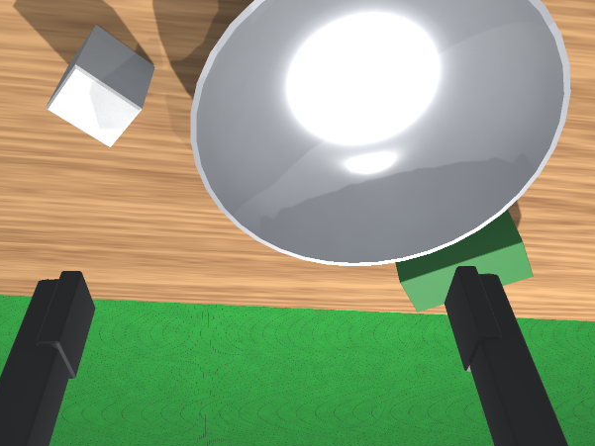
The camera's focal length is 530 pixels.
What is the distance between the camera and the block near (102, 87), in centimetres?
26.8 cm

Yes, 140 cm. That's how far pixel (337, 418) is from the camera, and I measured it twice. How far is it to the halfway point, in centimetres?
70 cm

